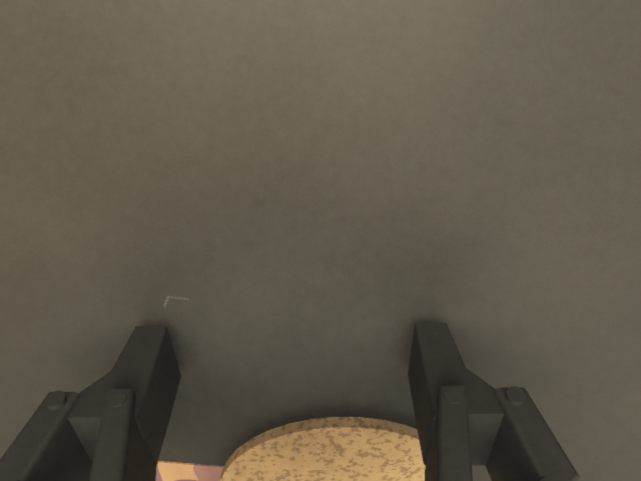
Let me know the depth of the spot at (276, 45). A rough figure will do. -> 10 cm
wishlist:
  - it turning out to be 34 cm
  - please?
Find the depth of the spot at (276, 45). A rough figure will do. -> 10 cm
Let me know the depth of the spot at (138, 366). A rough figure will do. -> 13 cm
